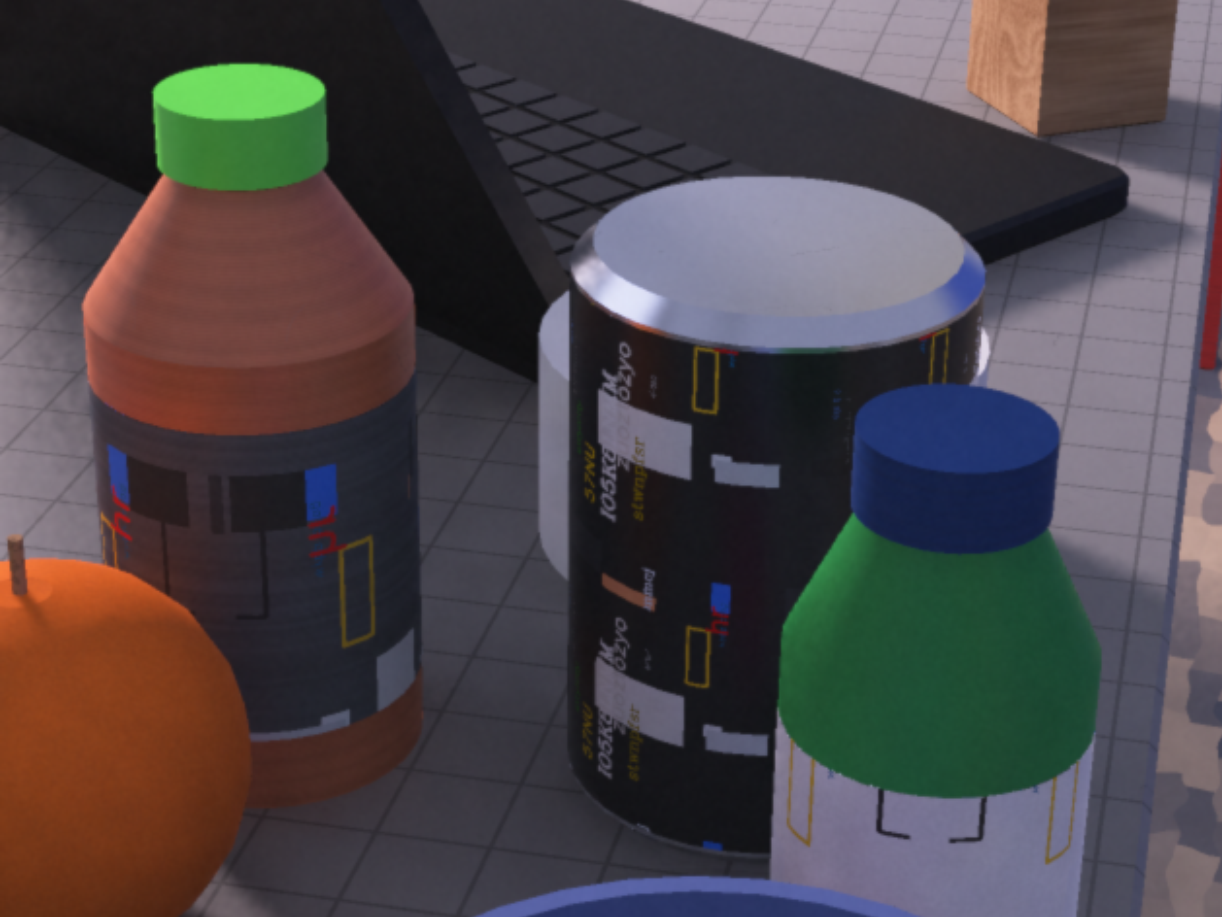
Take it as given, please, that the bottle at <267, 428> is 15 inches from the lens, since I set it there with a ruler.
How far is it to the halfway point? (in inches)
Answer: 7.5 inches
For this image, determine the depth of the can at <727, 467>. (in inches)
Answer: about 14.5 inches
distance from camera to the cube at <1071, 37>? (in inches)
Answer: about 26.3 inches
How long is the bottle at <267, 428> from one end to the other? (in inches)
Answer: about 4.2 inches
